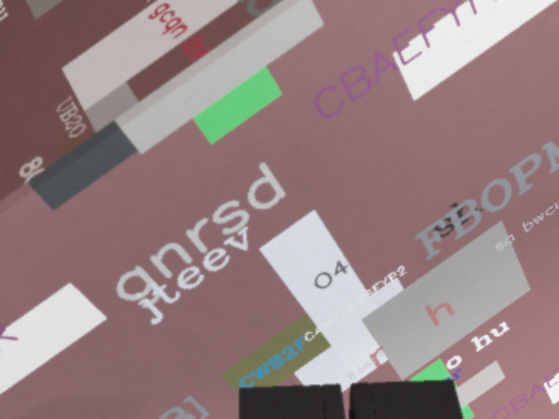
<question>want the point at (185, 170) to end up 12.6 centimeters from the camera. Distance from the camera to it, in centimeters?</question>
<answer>10.3cm</answer>
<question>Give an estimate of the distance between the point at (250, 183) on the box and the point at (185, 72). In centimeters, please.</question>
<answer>1.8cm</answer>
